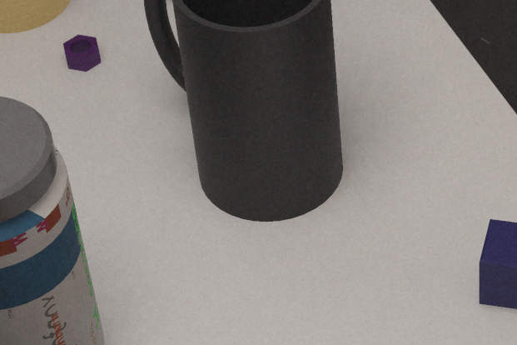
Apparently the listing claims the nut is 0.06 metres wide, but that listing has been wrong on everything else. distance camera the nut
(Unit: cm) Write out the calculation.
Actual size ≈ 1.5 cm
Endpoints: (66, 56), (98, 49)
Apparent size = sqrt((98 - 66)^2 + (56 - 49)^2) = 33 px
Focal length ≈ 1910 px
Distance = focal length * actual size / apparent size = 1910 * 1.5 / 33 = 86.8 cm
